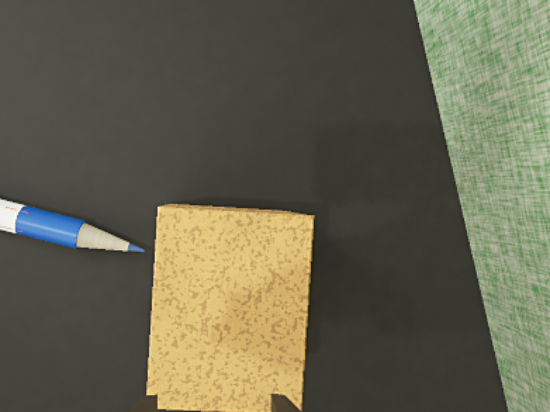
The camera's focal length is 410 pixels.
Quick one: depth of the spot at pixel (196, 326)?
approx. 15.9 centimetres
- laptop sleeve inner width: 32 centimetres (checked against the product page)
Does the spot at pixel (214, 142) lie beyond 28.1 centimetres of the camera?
no
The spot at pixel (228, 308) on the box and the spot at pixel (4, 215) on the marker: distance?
approx. 12.3 centimetres
